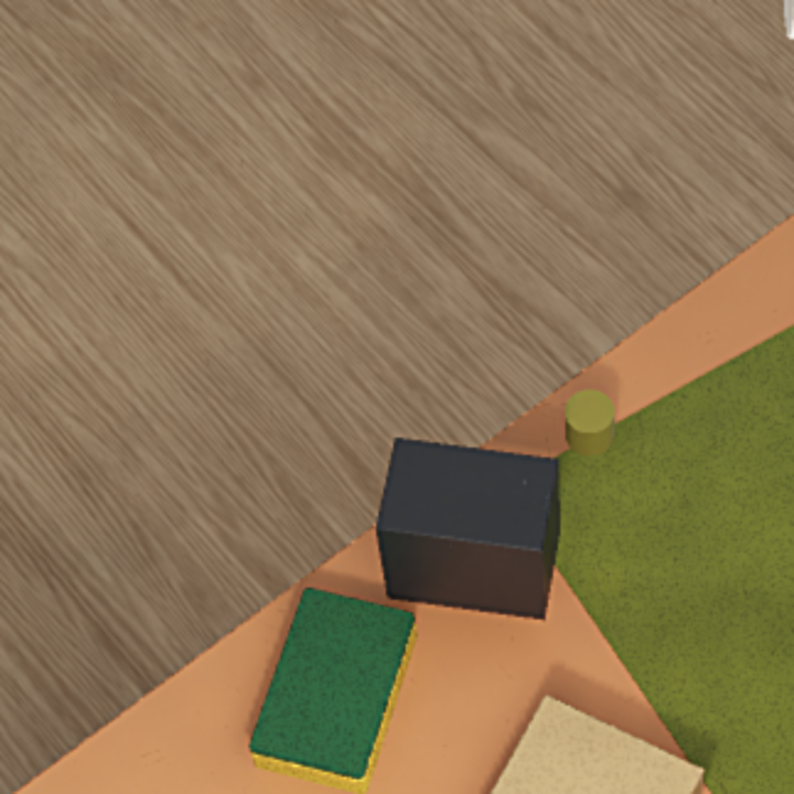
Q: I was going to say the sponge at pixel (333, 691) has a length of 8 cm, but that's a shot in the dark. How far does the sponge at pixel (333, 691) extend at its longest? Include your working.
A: Distance ≈ 135.2 cm
Opposite edges: (305, 777), (362, 600)
Apparent size = sqrt((362 - 305)^2 + (777 - 600)^2) = 186 px
Focal length ≈ 2500 px
Real size = distance * apparent size / focal length = 135.2 * 186 / 2500 = 10.1 cm
